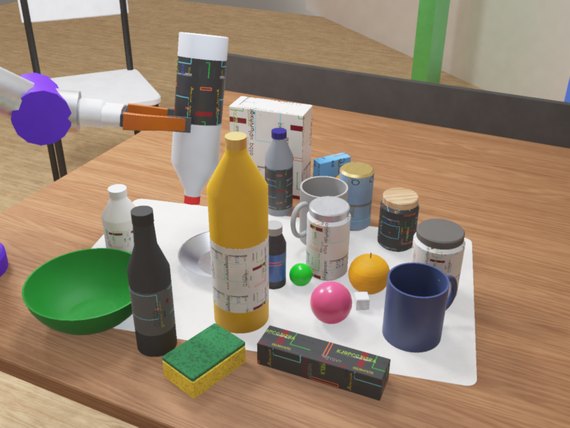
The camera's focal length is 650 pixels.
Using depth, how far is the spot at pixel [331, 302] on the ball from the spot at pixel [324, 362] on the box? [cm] 11.7 centimetres
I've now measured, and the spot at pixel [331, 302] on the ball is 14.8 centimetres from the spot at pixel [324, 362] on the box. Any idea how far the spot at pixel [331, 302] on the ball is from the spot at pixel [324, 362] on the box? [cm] 14.8 centimetres
